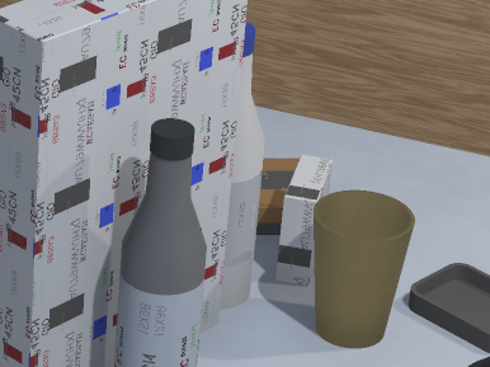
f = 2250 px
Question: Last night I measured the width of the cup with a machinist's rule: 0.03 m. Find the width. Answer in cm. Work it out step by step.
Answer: Actual size ≈ 3.0 cm (as stated)
Answer: 3.0 cm
